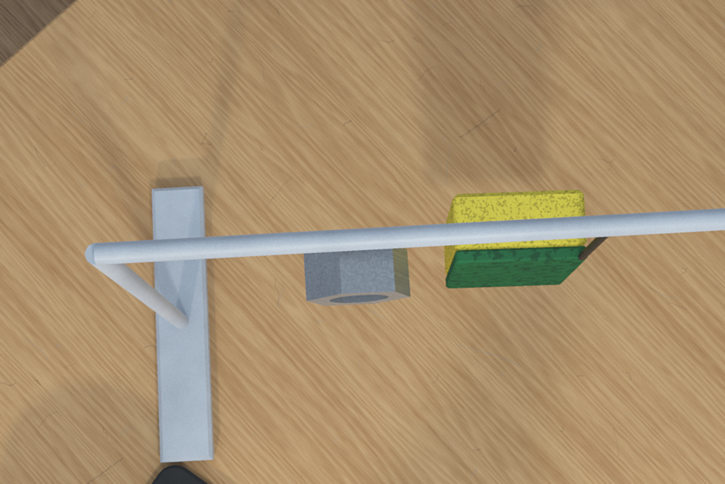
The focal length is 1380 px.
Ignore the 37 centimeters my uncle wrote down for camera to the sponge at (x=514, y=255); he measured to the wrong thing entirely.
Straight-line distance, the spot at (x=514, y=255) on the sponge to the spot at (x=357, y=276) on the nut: 10 centimeters.
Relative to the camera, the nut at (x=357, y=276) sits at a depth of 56 centimeters.
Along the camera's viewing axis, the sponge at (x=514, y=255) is 63 centimeters out.
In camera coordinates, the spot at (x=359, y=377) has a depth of 81 centimeters.
